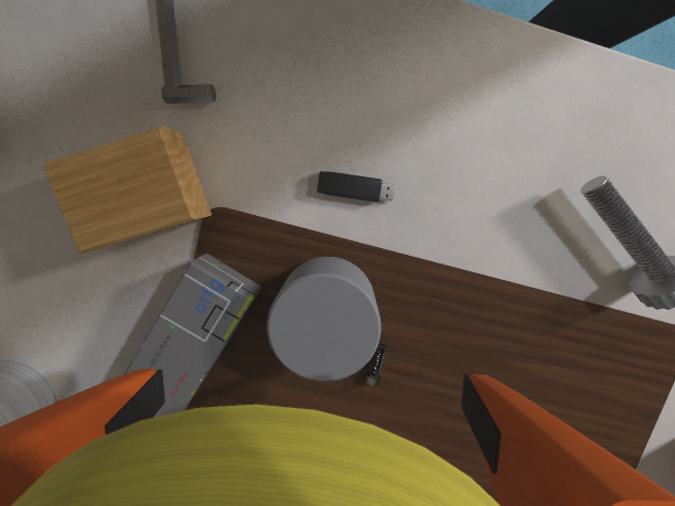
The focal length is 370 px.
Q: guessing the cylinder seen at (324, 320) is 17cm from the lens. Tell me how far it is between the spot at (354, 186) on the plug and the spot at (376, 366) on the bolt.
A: The distance is about 9cm.
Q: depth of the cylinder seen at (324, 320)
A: About 15cm from the camera.
